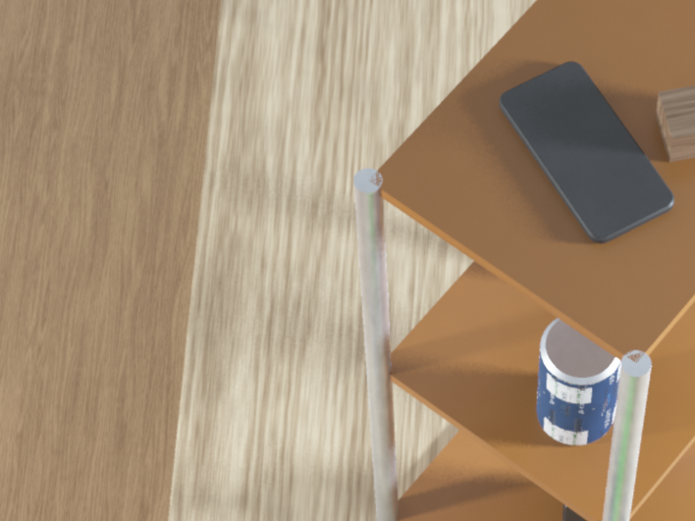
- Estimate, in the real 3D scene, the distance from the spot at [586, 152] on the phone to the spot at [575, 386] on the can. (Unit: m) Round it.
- ~0.2 metres
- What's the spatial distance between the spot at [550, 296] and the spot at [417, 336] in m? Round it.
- ~0.3 metres
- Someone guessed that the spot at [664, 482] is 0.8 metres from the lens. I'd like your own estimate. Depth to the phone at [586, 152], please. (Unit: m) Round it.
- ~2 metres
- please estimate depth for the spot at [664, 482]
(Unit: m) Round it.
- ~2.5 metres
